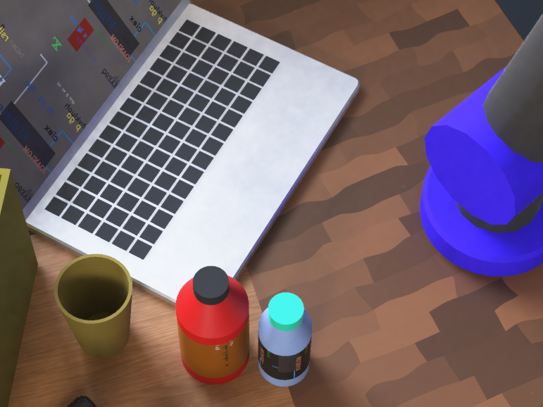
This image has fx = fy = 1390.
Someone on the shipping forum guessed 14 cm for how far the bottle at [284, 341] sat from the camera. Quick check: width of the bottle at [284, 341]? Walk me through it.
Distance ≈ 118.4 cm
Edge pixels: (258, 339), (310, 339)
Size in the image = 310 - 258 = 52 px
Physical size = distance × size in the image / focal length = 118.4 × 52 / 1390 = 4.4 cm
